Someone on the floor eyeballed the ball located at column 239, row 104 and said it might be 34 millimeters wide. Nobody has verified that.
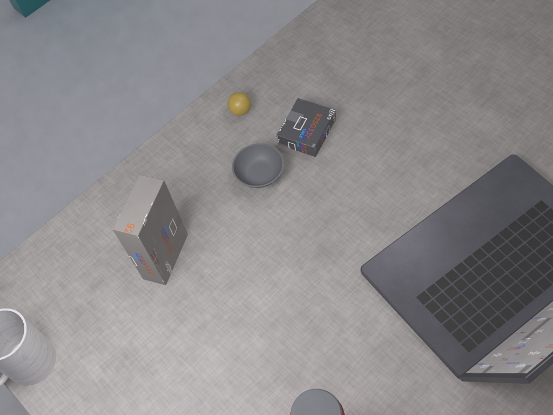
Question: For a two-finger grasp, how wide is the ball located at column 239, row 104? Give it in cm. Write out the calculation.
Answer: Depth ≈ 130.6 cm
Edges: (227, 103), (250, 103)
Apparent size = 250 - 227 = 23 px
Focal length ≈ 730 px
True size = depth × apparent size / focal length = 130.6 × 23 / 730 = 4.1 cm
